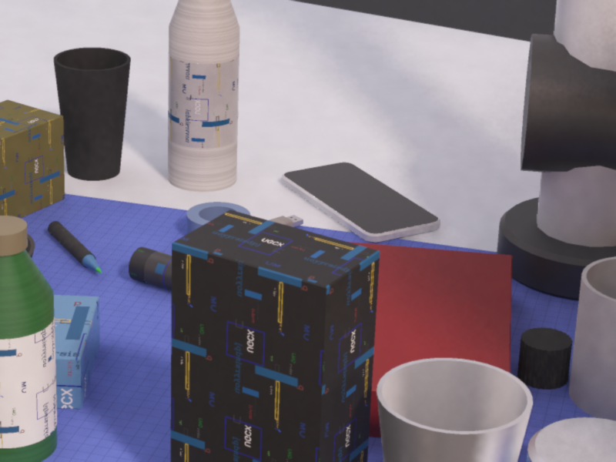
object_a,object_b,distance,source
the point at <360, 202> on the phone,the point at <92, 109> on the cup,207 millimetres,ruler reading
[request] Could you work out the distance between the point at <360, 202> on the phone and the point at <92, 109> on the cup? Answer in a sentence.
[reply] The segment joining the point at <360, 202> on the phone and the point at <92, 109> on the cup has a length of 207 millimetres.
